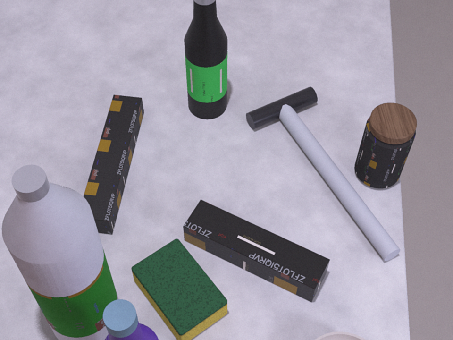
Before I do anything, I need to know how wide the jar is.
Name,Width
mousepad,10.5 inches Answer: 2.5 inches
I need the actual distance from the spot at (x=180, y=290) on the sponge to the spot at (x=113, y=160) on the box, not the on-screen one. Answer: 8.6 inches
